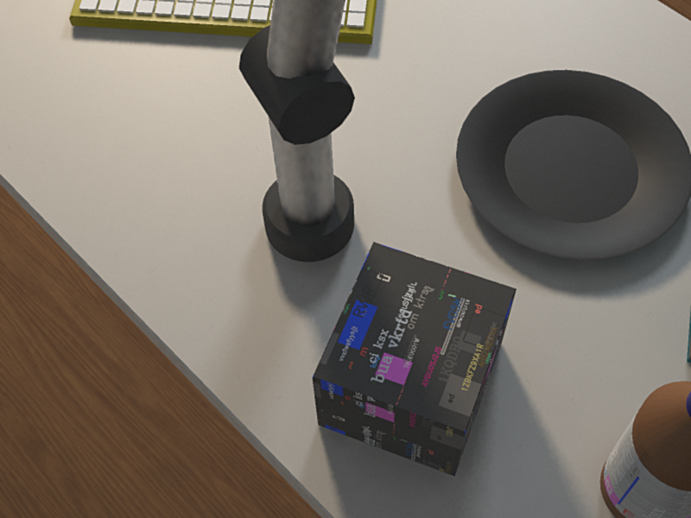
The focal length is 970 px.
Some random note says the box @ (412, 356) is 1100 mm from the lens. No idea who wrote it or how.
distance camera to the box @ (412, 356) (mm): 676
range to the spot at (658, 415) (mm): 608
